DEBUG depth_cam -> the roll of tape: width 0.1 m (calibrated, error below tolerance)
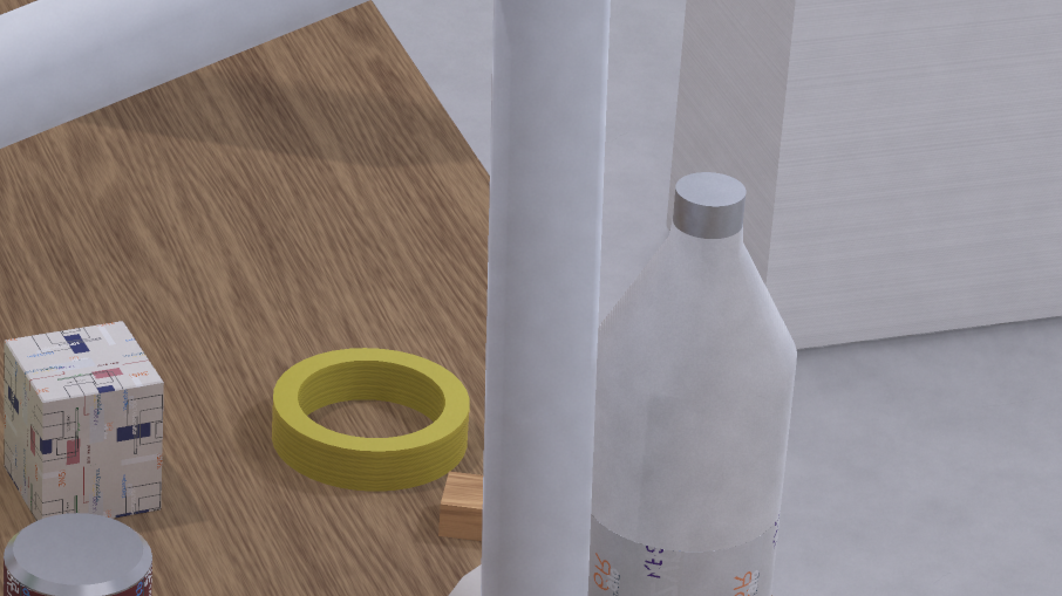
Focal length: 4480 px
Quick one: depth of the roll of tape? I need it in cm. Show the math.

Actual span ≈ 10.0 cm (as stated)
Edge pixels: (272, 413), (468, 426)
Span in the image = √((468 - 272)² + (426 - 413)²) = 196 px
Depth = focal length · actual span / span in the image = 4480 · 10.0 / 196 = 228.6 cm
